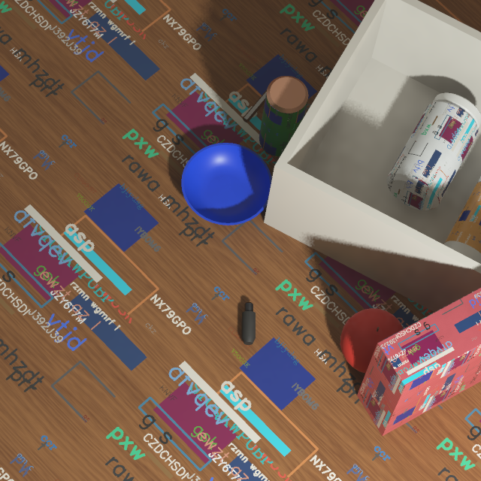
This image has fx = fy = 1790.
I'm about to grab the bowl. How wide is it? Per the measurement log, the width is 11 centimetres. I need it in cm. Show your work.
True span: about 11.0 cm (your figure)
No estimate is needed, so the answer is 11.0 cm.
